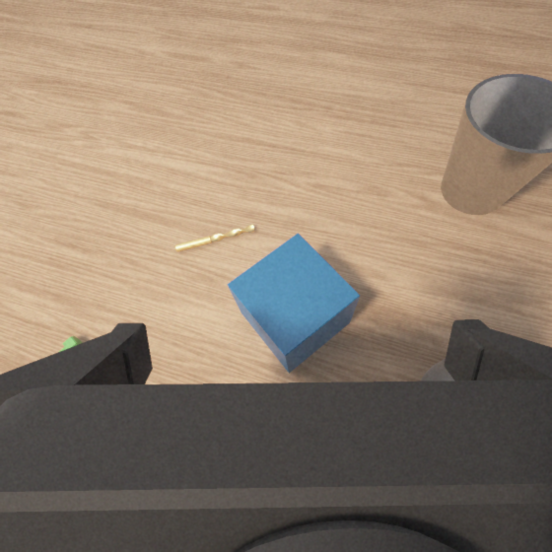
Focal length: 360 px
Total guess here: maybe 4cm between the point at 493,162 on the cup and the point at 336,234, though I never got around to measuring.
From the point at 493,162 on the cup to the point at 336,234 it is 11.5cm.
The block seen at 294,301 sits 20.8cm from the camera.
